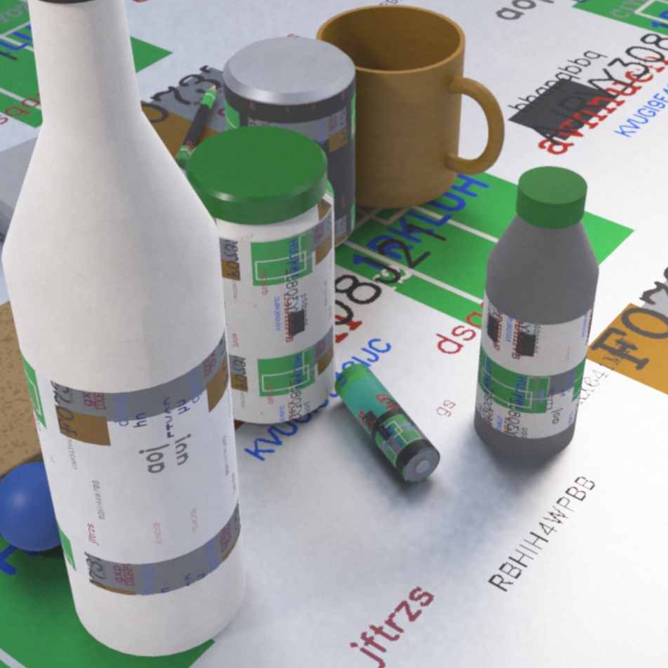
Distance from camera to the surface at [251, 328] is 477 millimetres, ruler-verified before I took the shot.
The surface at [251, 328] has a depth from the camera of 477 millimetres.
